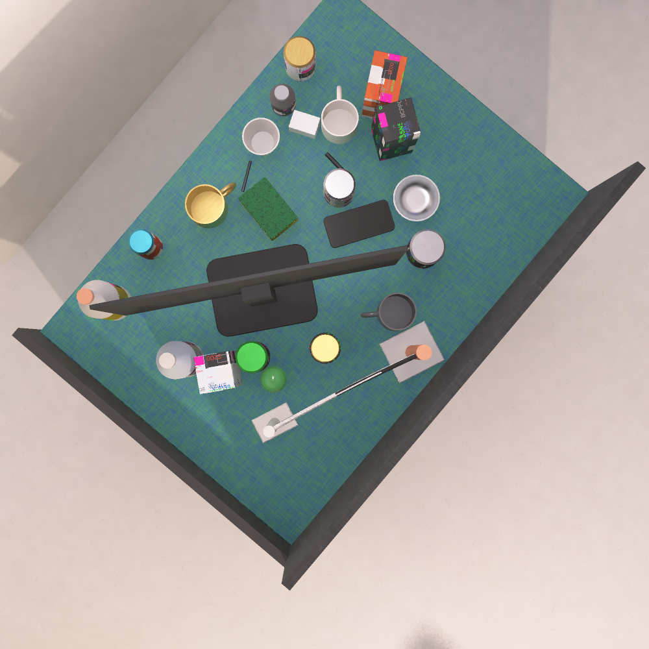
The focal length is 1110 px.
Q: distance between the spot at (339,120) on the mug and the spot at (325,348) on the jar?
About 0.51 meters, straight-line.

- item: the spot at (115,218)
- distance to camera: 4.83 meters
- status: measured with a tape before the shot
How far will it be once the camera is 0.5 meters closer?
It works out to 4.33 meters.

